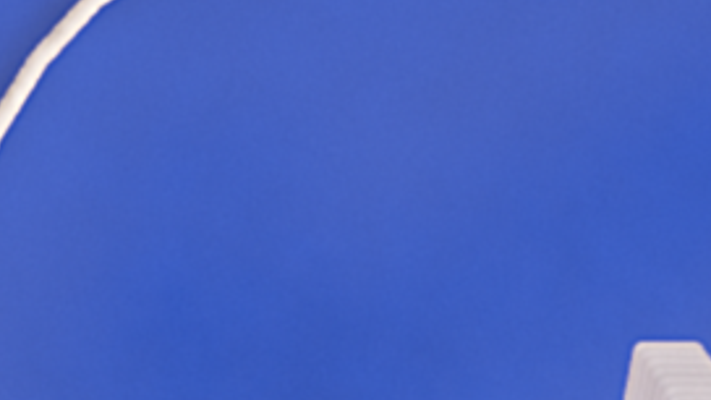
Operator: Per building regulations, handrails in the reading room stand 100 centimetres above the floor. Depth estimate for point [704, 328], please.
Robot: 25.3 centimetres
